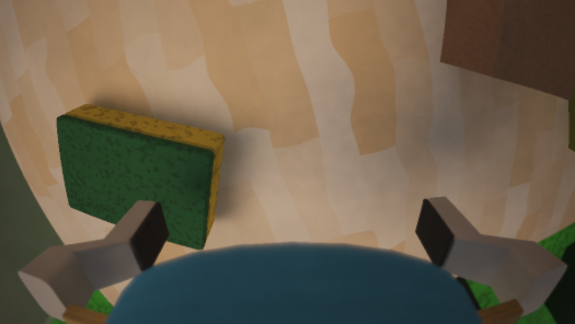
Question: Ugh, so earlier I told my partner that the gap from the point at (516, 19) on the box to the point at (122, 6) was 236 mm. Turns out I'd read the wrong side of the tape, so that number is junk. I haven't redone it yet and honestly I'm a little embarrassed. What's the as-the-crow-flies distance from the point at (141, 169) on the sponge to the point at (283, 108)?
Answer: approx. 75 mm

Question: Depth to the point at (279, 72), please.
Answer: approx. 129 mm

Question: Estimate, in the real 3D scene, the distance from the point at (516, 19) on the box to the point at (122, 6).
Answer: approx. 179 mm

